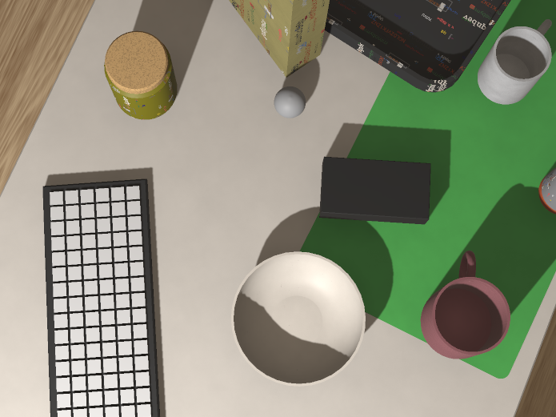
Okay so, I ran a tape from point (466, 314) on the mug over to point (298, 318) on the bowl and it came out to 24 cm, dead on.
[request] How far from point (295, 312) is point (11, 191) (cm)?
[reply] 45 cm
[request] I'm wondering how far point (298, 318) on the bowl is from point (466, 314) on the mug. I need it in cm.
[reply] 24 cm
